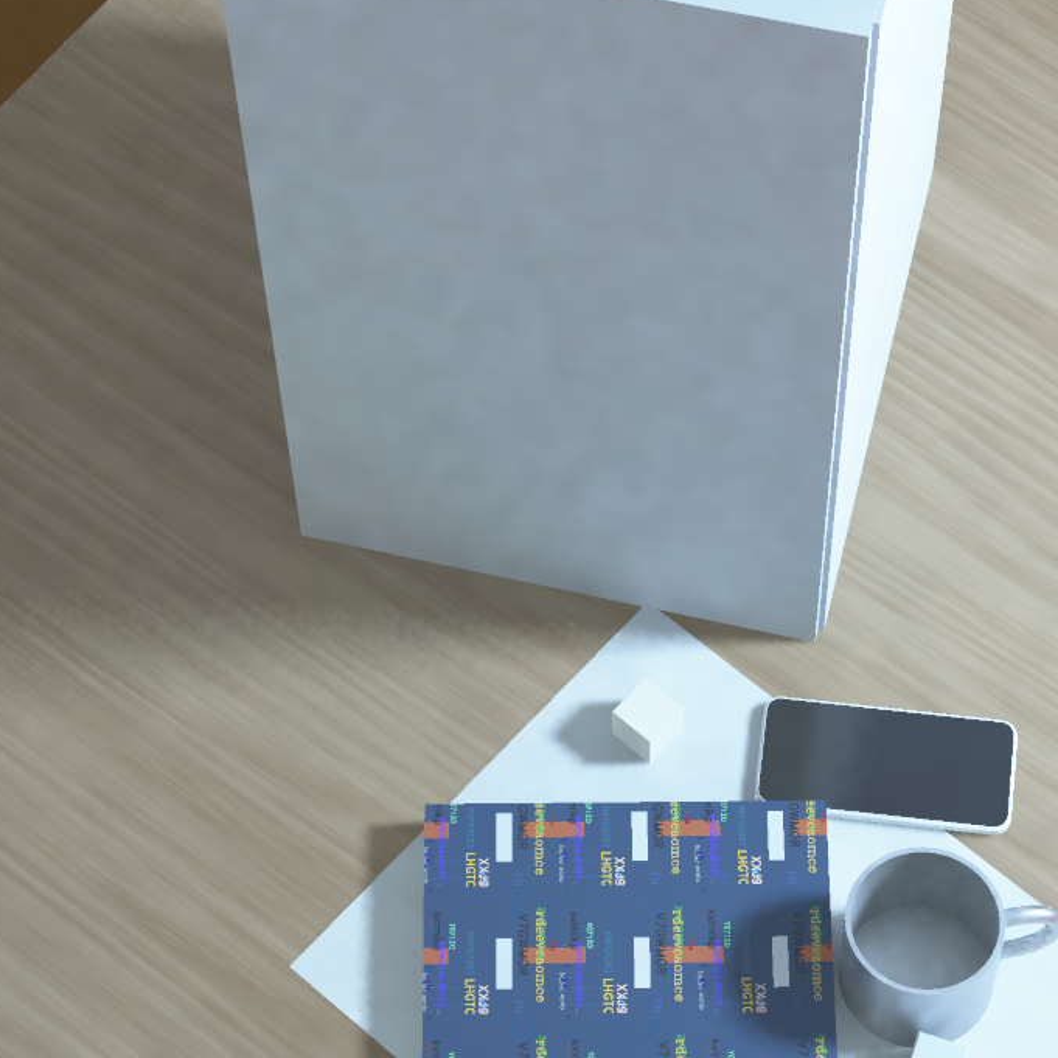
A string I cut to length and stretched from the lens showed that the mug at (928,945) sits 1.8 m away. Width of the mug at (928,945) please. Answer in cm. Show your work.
Depth = 180.0 cm (your figure)
Edges: (854, 1016), (987, 876)
Size in the image = √((987 − 854)² + (1016 − 876)²) = 193 px
Focal length ≈ 3990 px
Real size = depth × size in the image ÷ focal length = 180.0 × 193 ÷ 3990 = 8.7 cm
